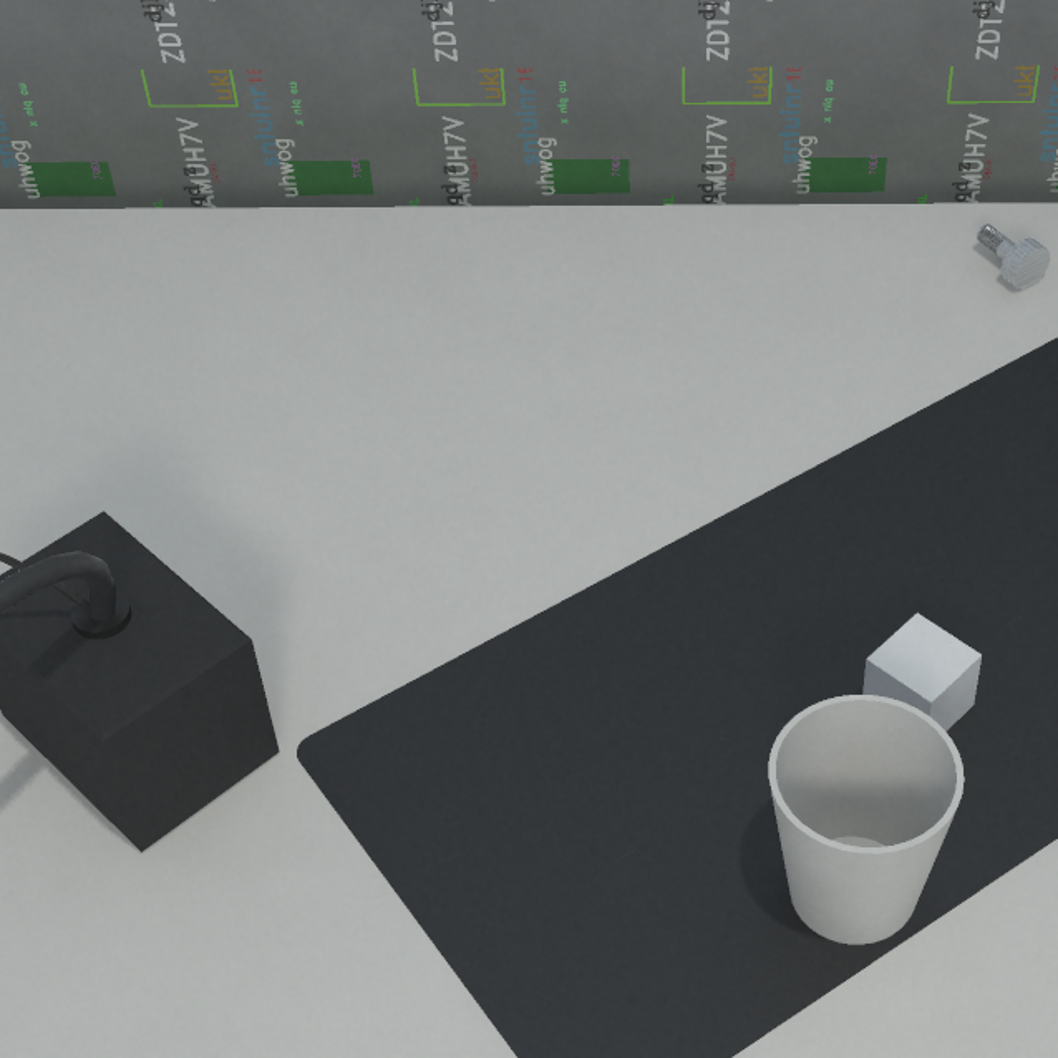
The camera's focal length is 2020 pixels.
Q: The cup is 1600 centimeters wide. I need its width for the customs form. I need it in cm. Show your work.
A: 1600 centimeters can't be right, so I'll go by the picture.
Distance from the camera ≈ 84.5 cm
Opposite edges: (780, 833), (958, 800)
Apparent size = √((958 − 780)² + (833 − 800)²) = 181 px
Actual size = distance from the camera × apparent size ÷ focal length = 84.5 × 181 ÷ 2020 = 7.6 cm
